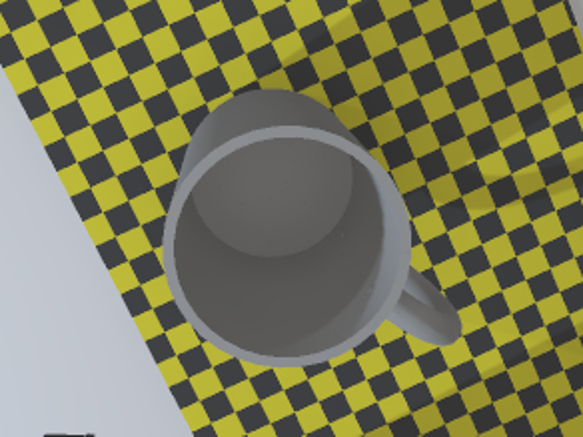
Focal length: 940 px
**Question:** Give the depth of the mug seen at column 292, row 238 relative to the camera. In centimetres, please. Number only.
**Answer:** 35.8

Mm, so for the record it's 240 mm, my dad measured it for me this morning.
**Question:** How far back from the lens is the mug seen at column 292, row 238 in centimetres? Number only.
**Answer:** 24

